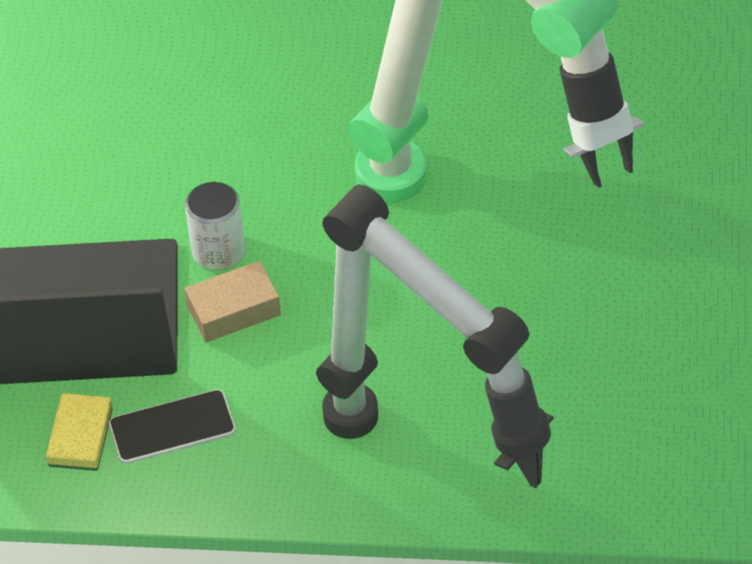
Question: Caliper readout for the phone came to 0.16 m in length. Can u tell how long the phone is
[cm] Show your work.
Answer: Physical size ≈ 16.0 cm (as stated)
There's nothing to calculate: the length is 16.0 cm.
